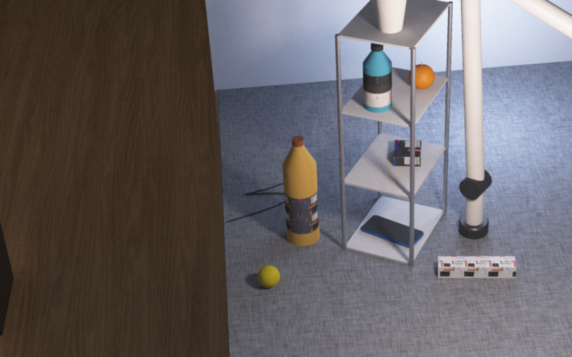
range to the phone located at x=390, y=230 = 3.08 metres
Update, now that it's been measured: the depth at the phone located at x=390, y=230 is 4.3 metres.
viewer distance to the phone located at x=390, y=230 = 4.3 metres
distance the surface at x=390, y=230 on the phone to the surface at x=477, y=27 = 0.88 metres
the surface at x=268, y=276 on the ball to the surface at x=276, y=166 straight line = 0.79 metres
